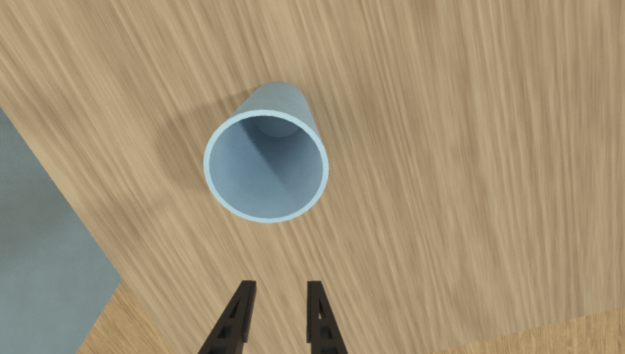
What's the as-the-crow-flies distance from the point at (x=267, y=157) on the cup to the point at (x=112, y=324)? 143.5 cm
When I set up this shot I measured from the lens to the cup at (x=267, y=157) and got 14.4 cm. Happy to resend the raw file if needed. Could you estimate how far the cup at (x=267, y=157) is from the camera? 14.4 cm
